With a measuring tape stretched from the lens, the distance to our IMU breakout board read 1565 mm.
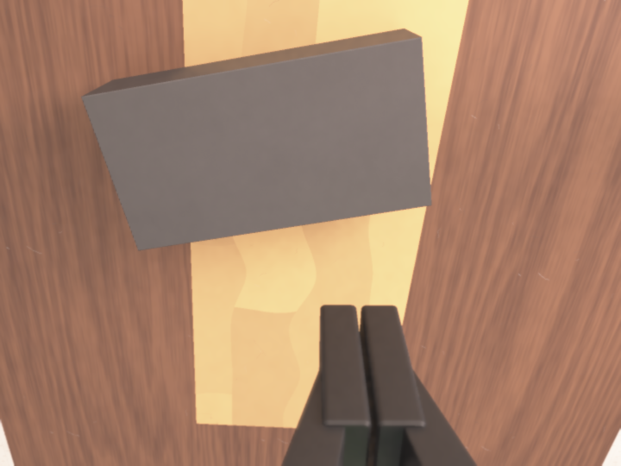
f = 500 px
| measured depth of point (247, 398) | 523 mm |
